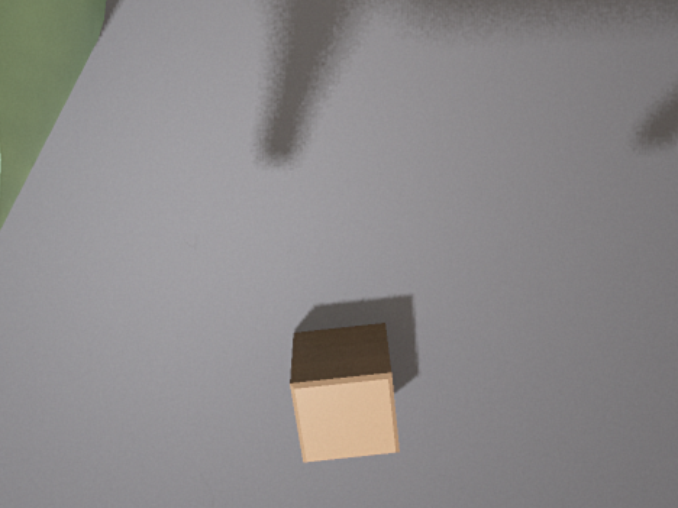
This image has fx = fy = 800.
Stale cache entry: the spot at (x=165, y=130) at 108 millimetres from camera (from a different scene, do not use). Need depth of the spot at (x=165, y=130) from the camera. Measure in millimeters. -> 205 millimetres, roughly.
